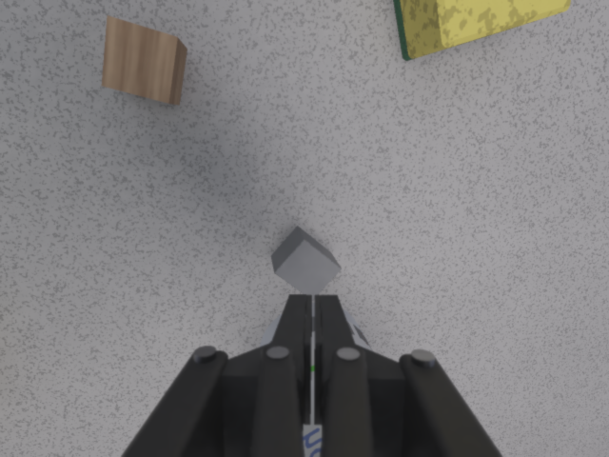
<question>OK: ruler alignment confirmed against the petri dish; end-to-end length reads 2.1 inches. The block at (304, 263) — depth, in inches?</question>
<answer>6.8 inches</answer>
